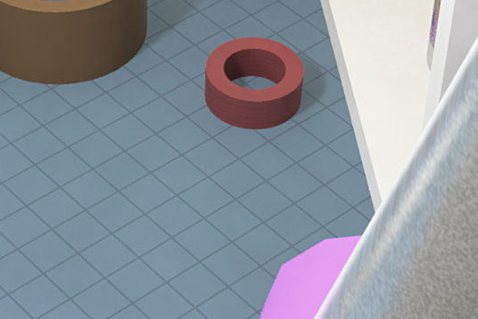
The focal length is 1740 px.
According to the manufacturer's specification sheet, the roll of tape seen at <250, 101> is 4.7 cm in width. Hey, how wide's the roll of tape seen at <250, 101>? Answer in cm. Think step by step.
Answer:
True size ≈ 4.7 cm, as given
So the width is 4.7 cm.
